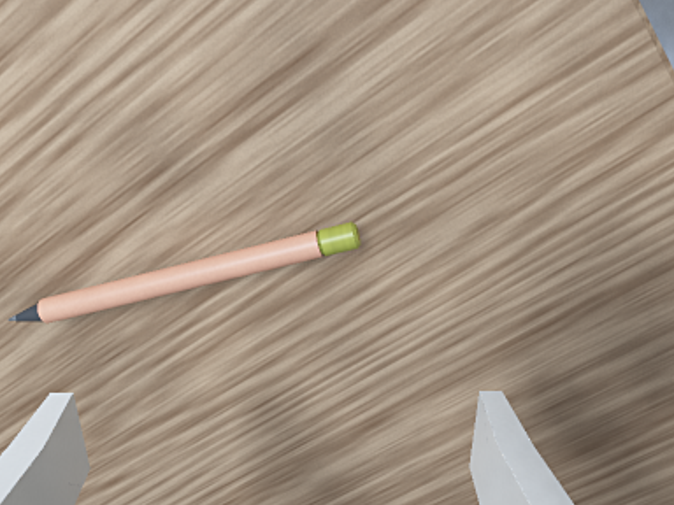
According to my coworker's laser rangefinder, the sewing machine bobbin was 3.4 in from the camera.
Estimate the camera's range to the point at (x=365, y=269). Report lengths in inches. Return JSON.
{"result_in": 8.1}

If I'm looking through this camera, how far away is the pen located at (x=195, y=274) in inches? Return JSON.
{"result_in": 7.8}

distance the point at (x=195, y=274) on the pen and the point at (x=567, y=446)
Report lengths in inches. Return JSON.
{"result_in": 5.8}

